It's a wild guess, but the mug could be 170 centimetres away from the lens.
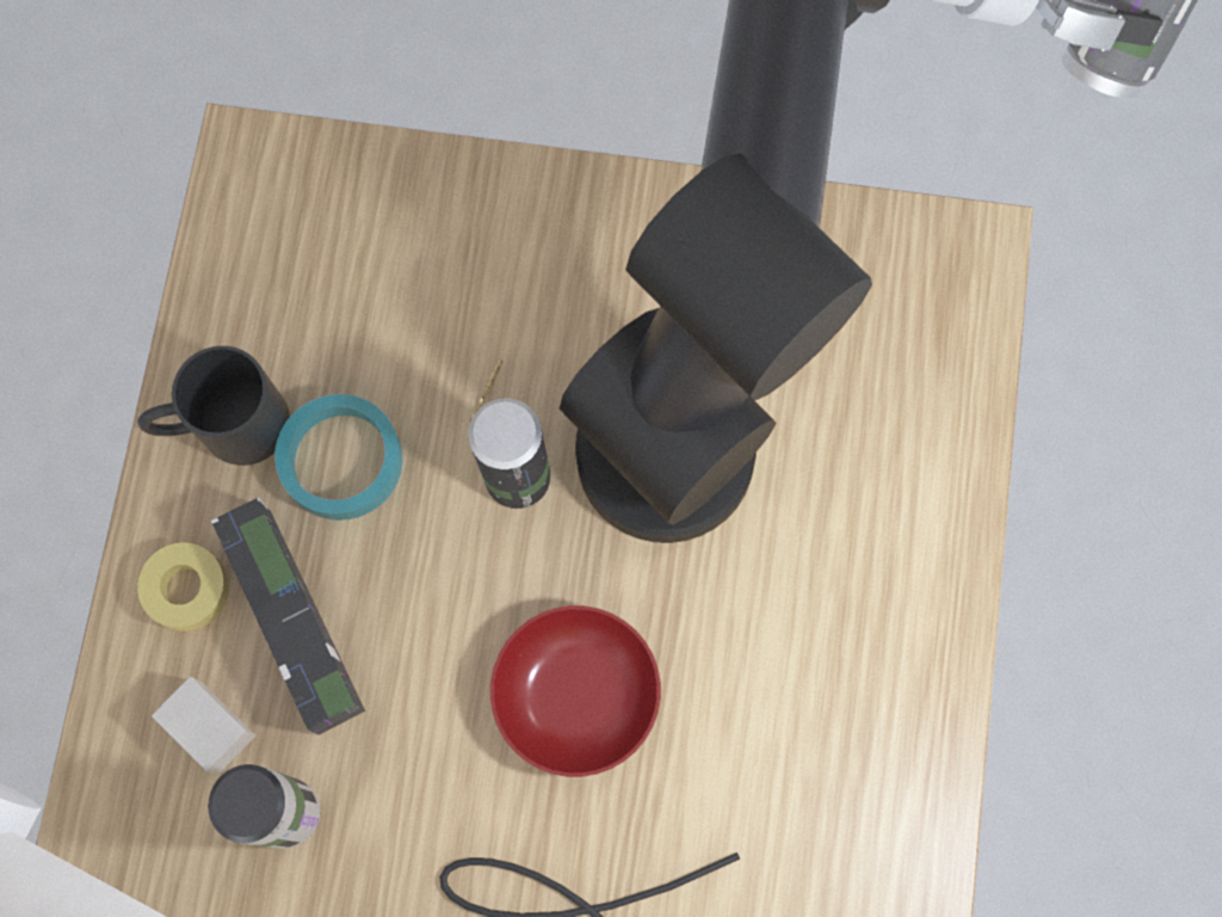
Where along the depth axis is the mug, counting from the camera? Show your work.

True size ≈ 9.0 cm
Edge pixels: (173, 384), (284, 424)
Apparent size = sqrt((284 - 173)^2 + (424 - 384)^2) = 118 px
Focal length ≈ 1630 px
Depth = focal length * true size / apparent size = 1630 * 9.0 / 118 = 124.3 cm
